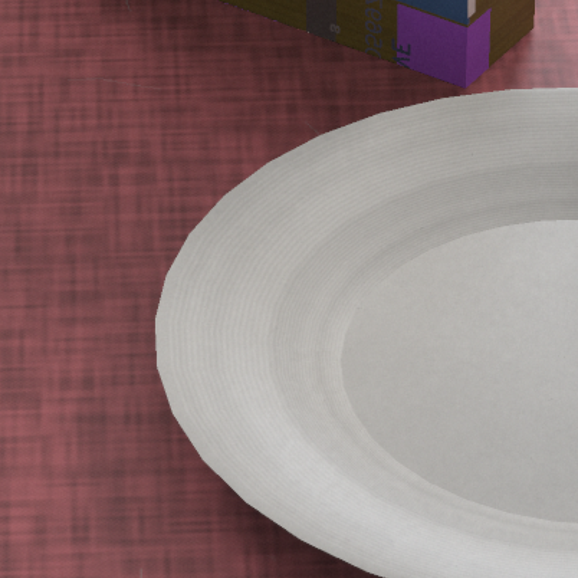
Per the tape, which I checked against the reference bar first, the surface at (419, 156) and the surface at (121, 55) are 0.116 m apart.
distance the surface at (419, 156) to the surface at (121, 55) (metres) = 0.116
